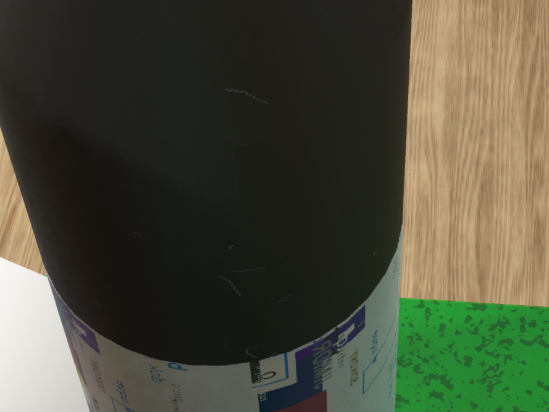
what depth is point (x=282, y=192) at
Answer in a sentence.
The scene depth at point (x=282, y=192) is 0.28 meters.
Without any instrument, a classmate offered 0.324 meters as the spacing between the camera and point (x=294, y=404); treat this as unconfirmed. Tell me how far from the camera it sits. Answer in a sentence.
Seen from the camera, point (x=294, y=404) lies at a depth of 0.349 meters.
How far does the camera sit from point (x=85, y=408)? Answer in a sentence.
In camera coordinates, point (x=85, y=408) has a depth of 0.498 meters.
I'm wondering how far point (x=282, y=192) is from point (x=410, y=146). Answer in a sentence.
Between point (x=410, y=146) and point (x=282, y=192), the distance is 1.257 meters.
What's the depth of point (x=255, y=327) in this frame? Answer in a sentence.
The scene depth at point (x=255, y=327) is 0.316 meters.
